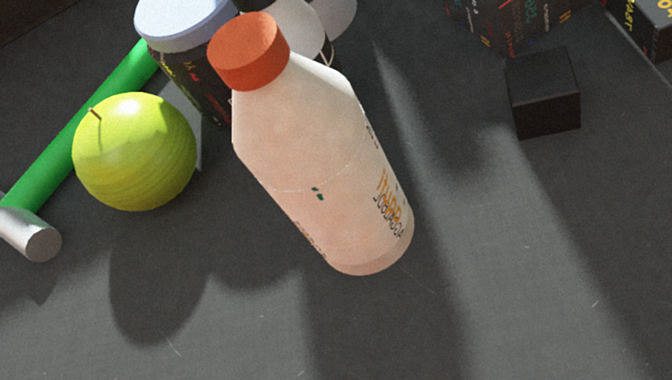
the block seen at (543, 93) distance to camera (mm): 317
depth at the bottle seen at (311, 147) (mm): 245
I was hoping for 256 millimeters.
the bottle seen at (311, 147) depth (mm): 245
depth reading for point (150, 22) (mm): 378
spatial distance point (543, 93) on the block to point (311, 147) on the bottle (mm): 146
